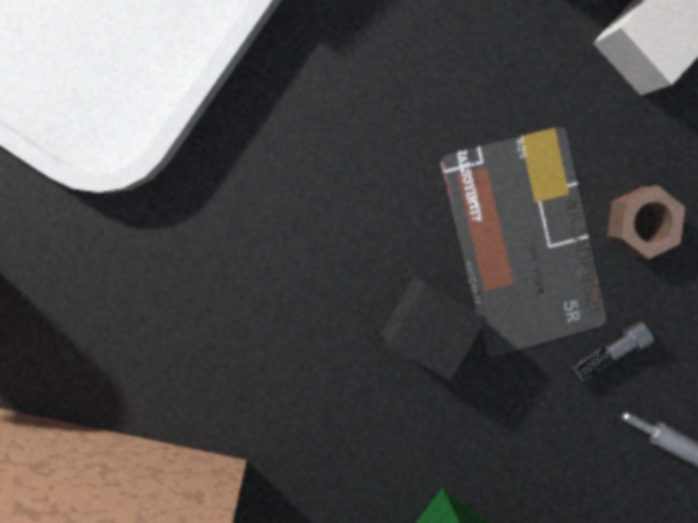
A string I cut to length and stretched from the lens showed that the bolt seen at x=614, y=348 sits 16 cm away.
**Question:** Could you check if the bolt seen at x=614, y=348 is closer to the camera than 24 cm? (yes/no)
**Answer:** yes

